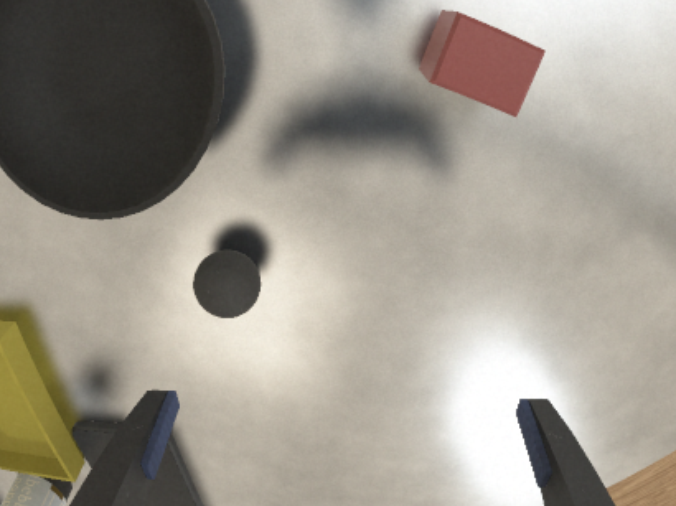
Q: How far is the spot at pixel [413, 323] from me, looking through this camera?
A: 24.4 cm
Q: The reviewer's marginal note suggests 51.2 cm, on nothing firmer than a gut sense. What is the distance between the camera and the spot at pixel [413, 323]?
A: 24.4 cm
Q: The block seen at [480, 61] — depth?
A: 15.1 cm
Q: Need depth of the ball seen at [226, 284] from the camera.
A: 20.5 cm
